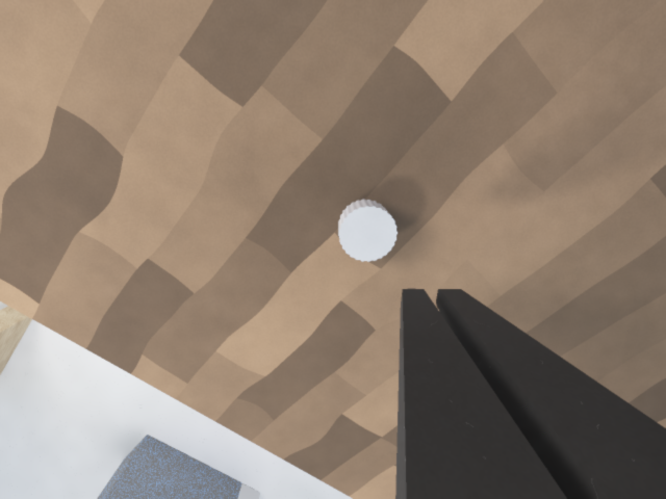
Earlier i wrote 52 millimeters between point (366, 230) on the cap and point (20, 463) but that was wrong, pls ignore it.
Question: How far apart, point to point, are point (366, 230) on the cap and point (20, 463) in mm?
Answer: 2481

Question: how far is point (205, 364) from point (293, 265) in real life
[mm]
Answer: 94

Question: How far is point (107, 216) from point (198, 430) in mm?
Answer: 1631

